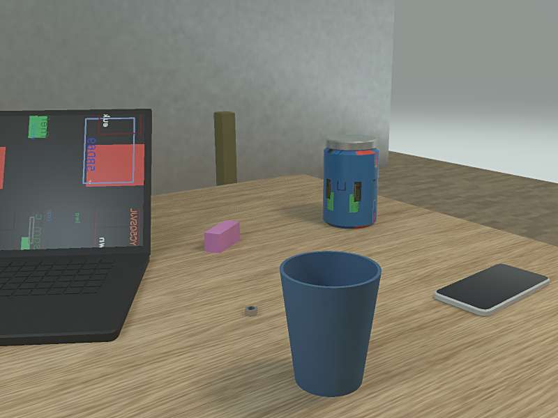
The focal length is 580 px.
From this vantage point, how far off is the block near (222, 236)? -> 32.4 in
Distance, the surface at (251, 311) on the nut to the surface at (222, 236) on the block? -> 8.5 in
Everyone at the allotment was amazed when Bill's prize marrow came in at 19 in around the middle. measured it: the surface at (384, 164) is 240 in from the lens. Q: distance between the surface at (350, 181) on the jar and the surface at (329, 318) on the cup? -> 18.6 in
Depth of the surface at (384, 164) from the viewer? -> 240 in
